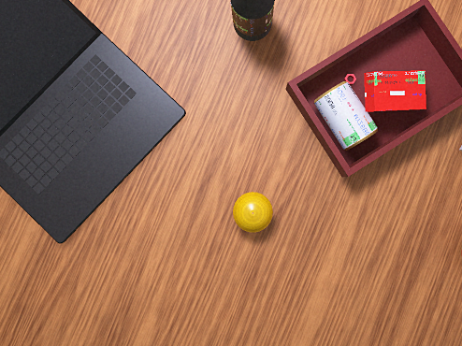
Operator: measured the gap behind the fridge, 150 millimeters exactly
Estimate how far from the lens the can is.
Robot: 1027 millimeters
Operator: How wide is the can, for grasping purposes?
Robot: 71 millimeters
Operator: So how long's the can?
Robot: 109 millimeters
